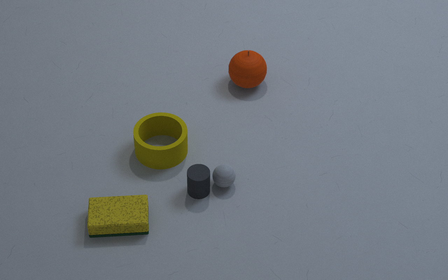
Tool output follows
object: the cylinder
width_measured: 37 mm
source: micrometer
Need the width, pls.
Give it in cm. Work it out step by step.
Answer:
Real size = 3.7 cm (your figure)
There's nothing to calculate: the width is 3.7 cm.
